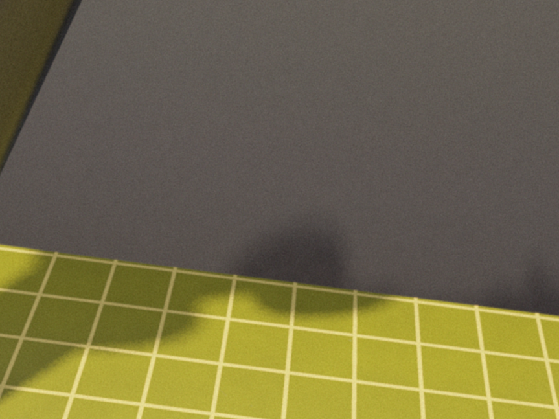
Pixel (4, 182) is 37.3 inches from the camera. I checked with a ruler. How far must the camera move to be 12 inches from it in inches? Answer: That comes to 25.3 inches.
